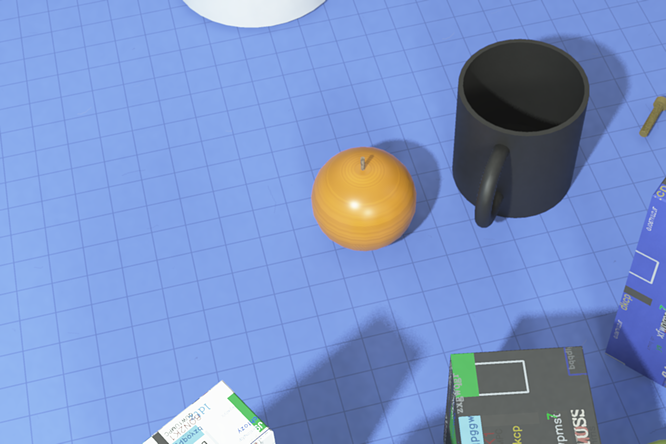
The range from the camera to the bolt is 0.796 m.
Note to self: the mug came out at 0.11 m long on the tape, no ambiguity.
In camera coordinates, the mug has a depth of 0.762 m.
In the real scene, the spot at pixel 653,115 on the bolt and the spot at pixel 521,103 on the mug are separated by 0.09 m, point to point.
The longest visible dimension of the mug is 0.11 m.
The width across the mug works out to 0.074 m.
